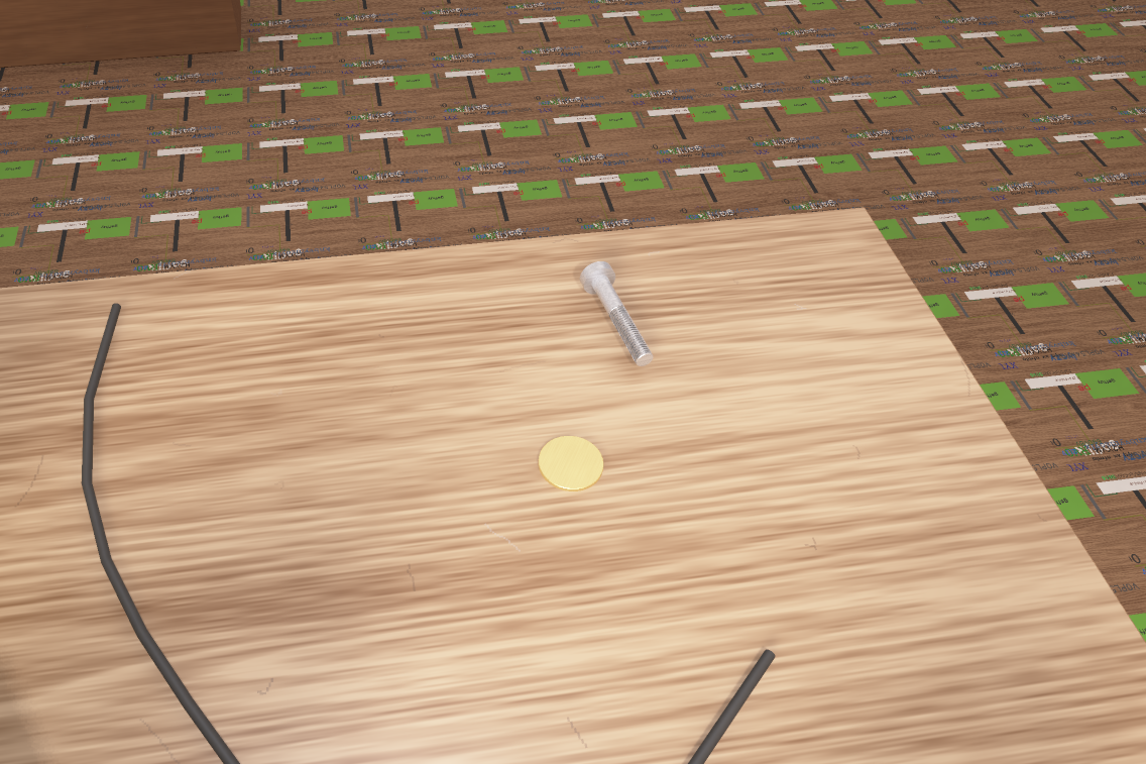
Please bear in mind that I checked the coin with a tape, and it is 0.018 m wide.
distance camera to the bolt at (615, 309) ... 0.304 m.
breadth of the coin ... 0.018 m.
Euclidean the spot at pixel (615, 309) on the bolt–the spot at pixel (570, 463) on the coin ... 0.058 m.
